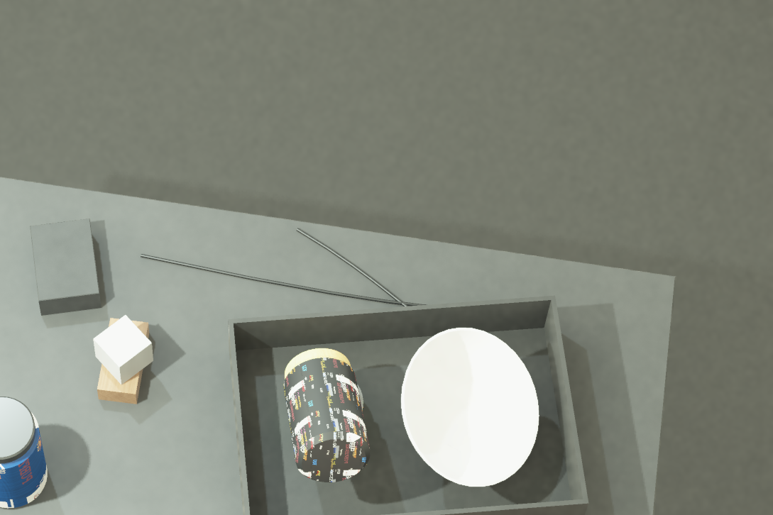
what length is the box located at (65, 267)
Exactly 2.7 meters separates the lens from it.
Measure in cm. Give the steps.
Depth ≈ 270.0 cm (your figure)
Edges: (59, 222), (70, 311)
Size in the image = √((70 - 59)² + (311 - 222)²) = 90 px
Focal length ≈ 2280 px
Actual size = depth · size in the image / focal length = 270.0 · 90 / 2280 = 10.7 cm
